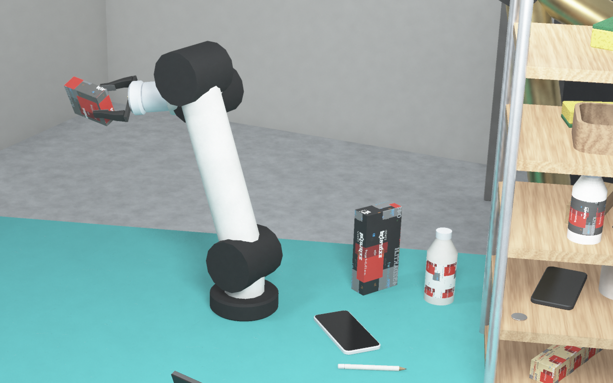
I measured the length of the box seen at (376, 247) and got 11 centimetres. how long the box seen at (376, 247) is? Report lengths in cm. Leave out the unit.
11
